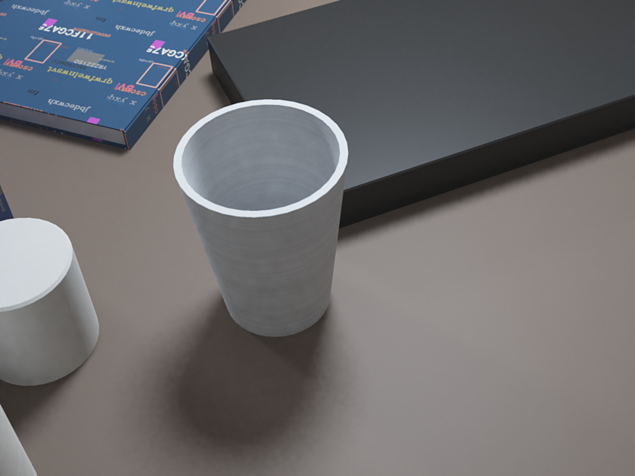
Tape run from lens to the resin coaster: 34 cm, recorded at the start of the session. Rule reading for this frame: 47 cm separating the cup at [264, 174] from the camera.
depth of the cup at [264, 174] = 47 cm.
